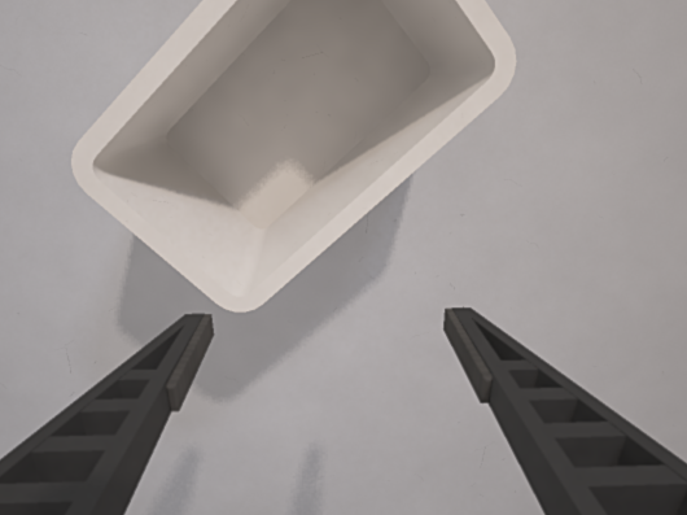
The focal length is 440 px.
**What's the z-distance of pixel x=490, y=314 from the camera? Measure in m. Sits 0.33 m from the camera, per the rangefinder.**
0.33

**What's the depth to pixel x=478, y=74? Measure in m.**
0.183

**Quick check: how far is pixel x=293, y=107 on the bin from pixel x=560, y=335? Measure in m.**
0.261

